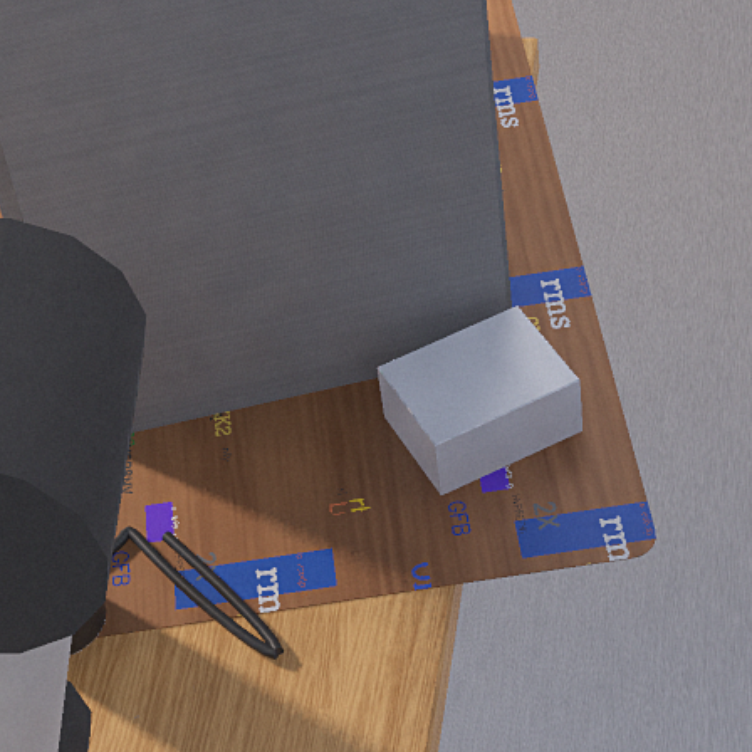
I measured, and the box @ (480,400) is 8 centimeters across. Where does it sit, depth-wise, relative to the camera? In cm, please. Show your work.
Actual size = 8.0 cm (from the question)
Opposite edges: (399, 436), (562, 361)
Size in the image = √((562 - 399)² + (436 - 361)²) = 179 px
Focal length ≈ 2140 px
Depth = focal length · actual size / size in the image = 2140 · 8.0 / 179 = 95.6 cm
